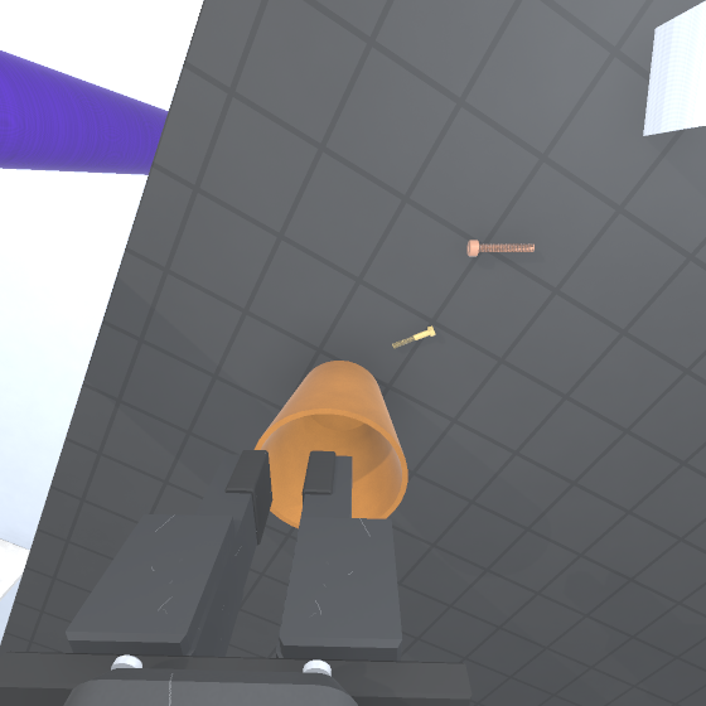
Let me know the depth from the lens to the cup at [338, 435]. The cup at [338, 435] sits 29.3 cm from the camera.
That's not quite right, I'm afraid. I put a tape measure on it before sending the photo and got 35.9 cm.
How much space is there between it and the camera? The z-distance from the camera to the cup at [338, 435] is 35.9 cm.
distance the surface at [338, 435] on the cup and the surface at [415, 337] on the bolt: The distance from the surface at [338, 435] on the cup to the surface at [415, 337] on the bolt is 11.3 cm.
